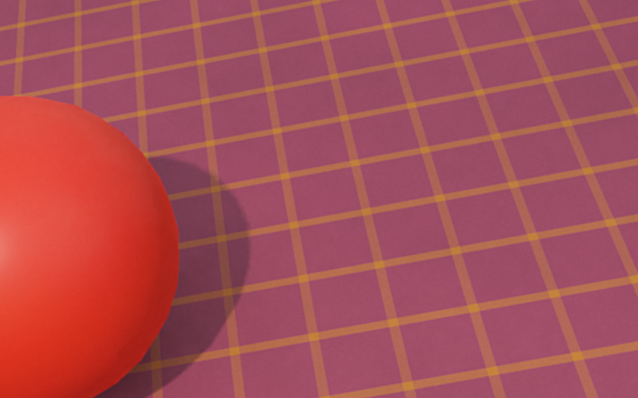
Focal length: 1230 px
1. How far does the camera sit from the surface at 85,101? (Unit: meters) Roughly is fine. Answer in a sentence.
That's 0.41 meters.
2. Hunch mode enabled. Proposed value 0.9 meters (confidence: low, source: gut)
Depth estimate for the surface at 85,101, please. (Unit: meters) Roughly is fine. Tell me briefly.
0.41 meters.
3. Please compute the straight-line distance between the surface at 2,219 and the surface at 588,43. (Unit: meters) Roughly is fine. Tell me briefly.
0.21 meters or so.
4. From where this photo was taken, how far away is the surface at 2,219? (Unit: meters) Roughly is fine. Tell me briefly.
Close to 0.27 meters.
